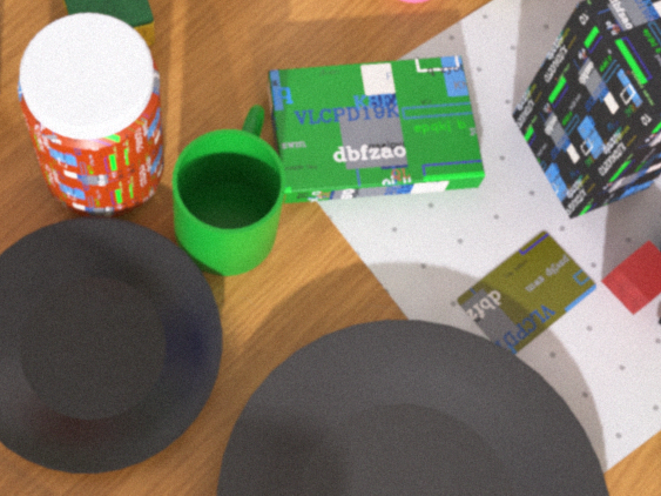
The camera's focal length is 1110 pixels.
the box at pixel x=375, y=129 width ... 10 cm.
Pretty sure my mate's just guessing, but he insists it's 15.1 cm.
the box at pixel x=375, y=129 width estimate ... 10 cm.
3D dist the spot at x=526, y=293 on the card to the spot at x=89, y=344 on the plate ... 30.6 cm.
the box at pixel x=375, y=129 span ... 14.5 cm.
